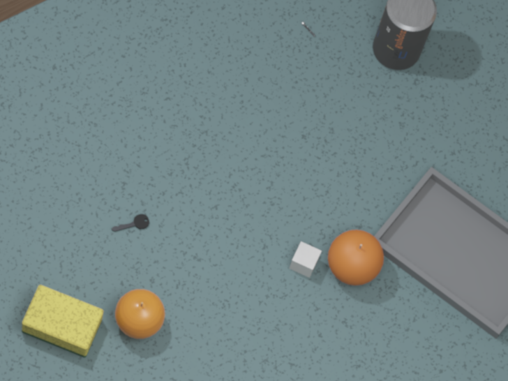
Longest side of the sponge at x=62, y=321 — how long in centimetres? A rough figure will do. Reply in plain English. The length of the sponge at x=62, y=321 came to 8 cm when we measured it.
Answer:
Based on your figure, 8 cm.
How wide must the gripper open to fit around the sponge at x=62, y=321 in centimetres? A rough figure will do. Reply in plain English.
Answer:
6 cm wide.
